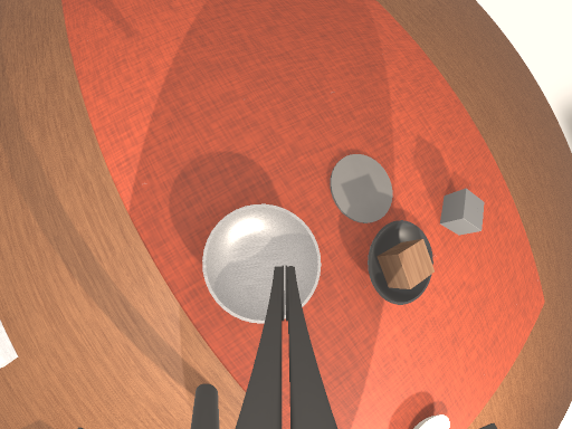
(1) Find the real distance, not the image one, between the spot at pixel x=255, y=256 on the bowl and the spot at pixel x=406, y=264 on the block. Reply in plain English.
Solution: Roughly 16.1 centimeters in a straight line.
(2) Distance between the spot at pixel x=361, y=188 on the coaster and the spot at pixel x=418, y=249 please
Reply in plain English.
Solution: roughly 10.1 centimeters
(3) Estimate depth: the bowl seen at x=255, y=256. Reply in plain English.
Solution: The camera is 27.7 centimeters from the bowl seen at x=255, y=256.
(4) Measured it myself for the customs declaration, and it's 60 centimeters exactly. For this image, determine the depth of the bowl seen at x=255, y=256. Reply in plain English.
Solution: Depth: 60 centimeters.
